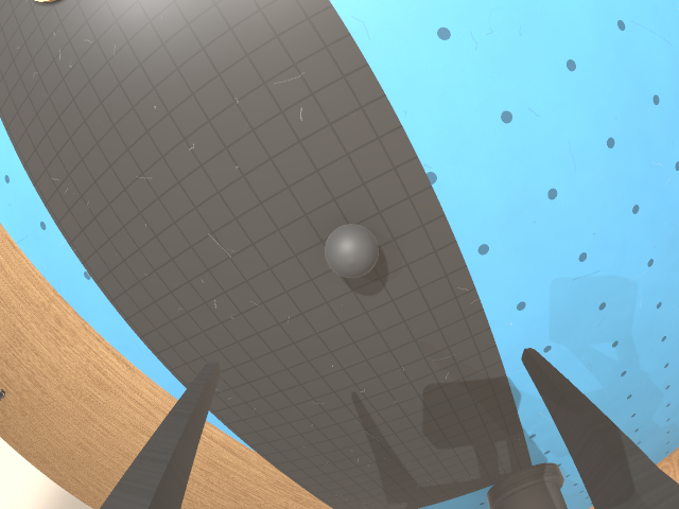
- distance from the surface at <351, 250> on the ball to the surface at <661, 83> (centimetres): 21.7
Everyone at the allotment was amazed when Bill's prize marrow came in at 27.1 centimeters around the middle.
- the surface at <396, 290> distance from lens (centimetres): 18.8
